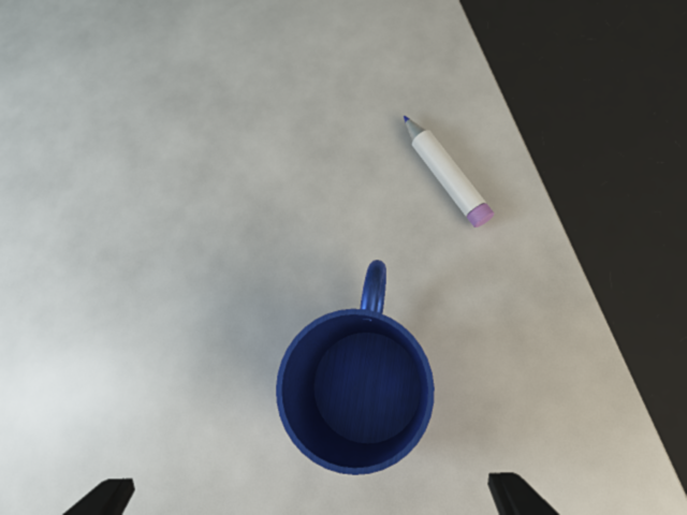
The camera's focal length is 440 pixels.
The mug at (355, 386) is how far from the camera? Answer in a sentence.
The mug at (355, 386) is at a depth of 296 millimetres.
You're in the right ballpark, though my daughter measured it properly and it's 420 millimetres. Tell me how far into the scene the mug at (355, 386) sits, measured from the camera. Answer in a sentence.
The mug at (355, 386) is at a depth of 420 millimetres.
